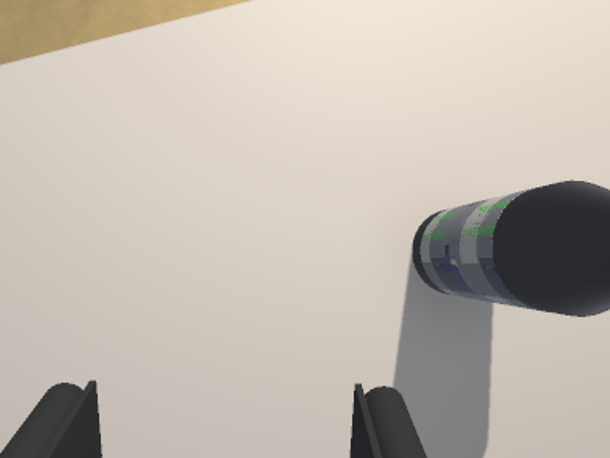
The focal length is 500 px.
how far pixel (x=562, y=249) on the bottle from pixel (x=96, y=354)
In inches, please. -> ~9.4 inches.
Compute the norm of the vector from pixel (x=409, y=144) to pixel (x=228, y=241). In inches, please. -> ~4.9 inches.
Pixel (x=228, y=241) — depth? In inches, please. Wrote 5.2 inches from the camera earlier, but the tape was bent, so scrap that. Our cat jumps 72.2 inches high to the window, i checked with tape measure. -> ~11.5 inches.
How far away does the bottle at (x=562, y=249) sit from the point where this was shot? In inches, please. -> ~6.9 inches.
